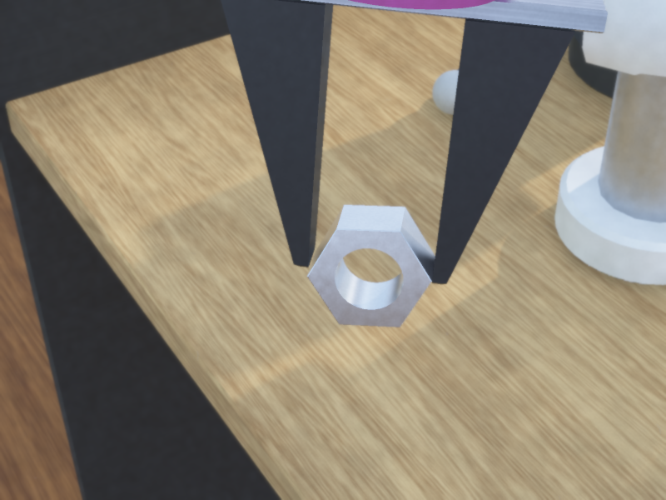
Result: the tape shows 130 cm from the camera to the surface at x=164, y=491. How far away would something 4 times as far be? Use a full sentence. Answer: That would be 520 cm.
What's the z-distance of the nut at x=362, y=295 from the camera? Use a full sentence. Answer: The z-distance from the camera to the nut at x=362, y=295 is 34.5 cm.
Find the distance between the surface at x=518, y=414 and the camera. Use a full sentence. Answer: Measured from the camera, the surface at x=518, y=414 is 64.8 cm away.
